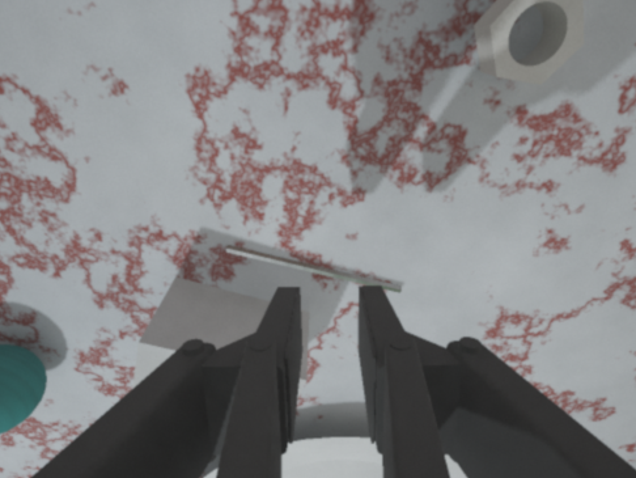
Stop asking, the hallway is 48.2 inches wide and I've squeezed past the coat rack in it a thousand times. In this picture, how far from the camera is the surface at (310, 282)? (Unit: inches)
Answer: 6.8 inches.
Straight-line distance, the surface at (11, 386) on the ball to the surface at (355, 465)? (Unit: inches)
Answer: 7.9 inches.
